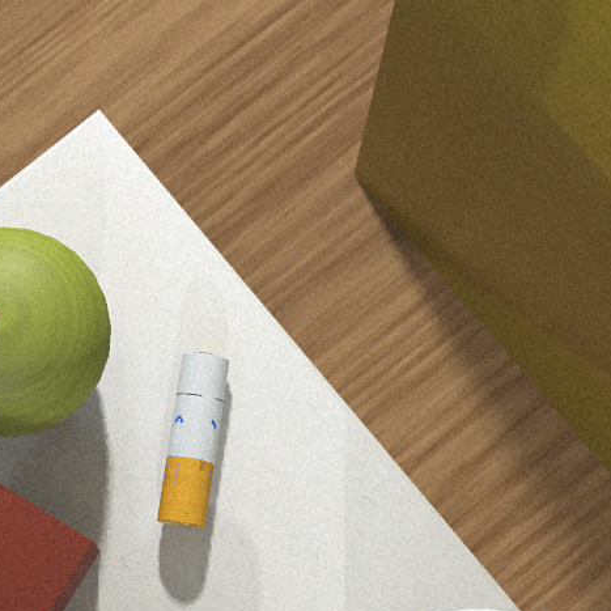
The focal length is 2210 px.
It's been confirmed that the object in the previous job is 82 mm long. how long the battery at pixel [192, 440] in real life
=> 67 mm or so.
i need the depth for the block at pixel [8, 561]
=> That's 796 mm.
